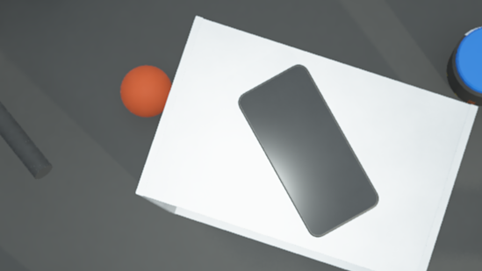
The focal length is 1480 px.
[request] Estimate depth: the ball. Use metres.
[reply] Around 1.59 m
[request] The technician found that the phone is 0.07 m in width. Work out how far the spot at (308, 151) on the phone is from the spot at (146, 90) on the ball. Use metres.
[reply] Around 0.32 m
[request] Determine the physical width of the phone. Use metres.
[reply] 0.07 m
